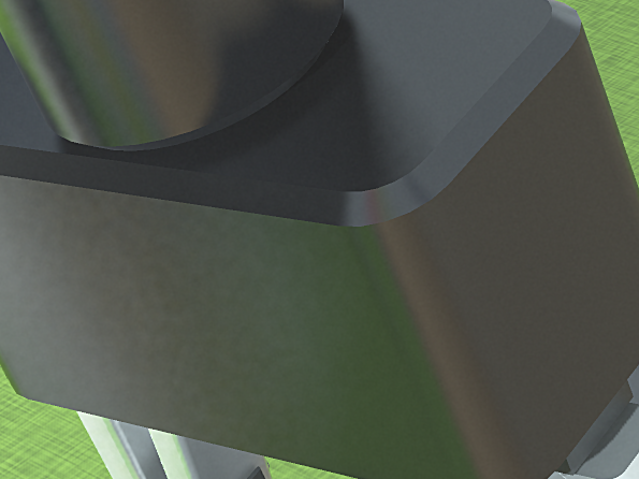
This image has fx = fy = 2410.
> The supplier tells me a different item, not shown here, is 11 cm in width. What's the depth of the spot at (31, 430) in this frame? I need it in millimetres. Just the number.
1040
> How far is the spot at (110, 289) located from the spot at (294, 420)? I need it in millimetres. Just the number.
32
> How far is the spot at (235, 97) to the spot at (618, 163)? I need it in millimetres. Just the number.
51
